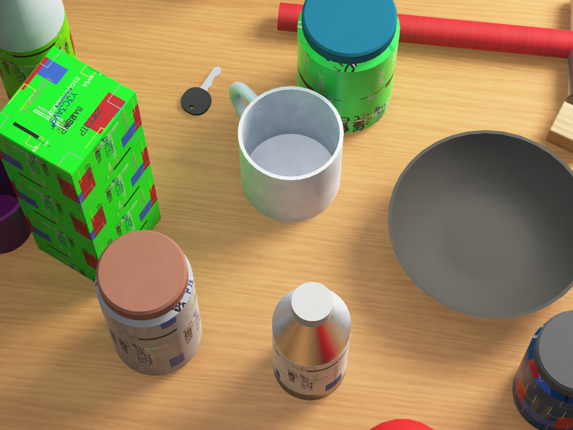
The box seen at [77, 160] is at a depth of 97.2 centimetres.
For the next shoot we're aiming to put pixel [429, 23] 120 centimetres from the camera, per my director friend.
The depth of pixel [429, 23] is 124.3 centimetres.
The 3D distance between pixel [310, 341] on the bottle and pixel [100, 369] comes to 20.5 centimetres.
